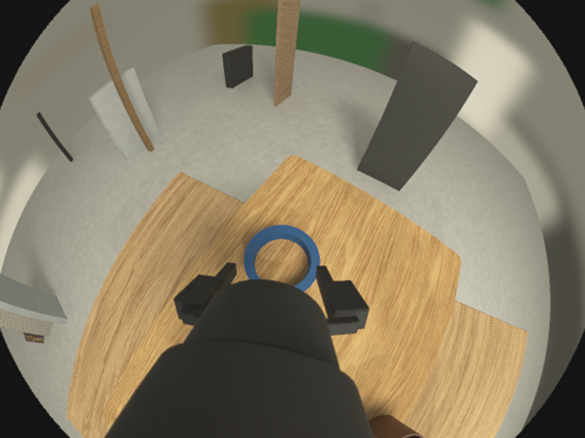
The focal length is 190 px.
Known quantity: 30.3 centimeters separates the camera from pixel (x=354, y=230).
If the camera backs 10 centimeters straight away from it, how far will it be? 40.3 centimeters
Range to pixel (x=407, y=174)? 123.3 centimeters
